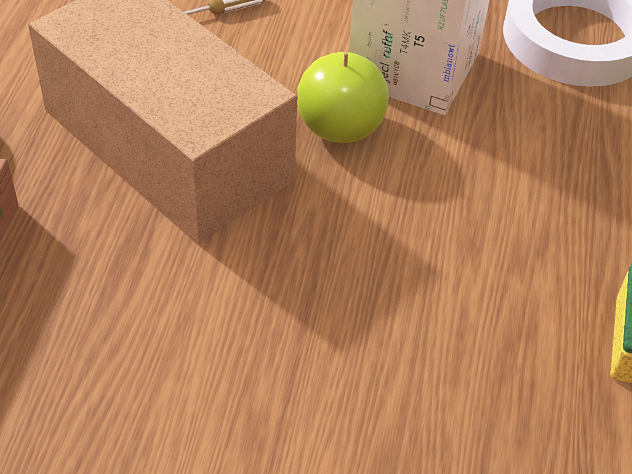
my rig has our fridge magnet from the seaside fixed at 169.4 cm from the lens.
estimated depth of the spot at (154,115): 64.9 cm
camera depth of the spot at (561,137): 76.1 cm
